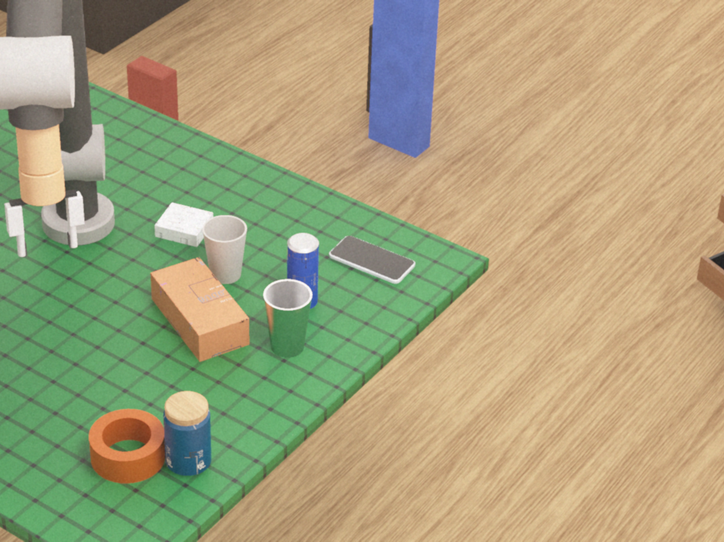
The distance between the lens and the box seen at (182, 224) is 3.26 meters.
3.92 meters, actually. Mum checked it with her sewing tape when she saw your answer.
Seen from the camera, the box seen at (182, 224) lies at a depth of 3.92 meters.
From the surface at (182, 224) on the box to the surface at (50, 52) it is 1 meter.
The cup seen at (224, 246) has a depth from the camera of 3.74 meters.
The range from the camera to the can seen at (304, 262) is 3.67 meters.
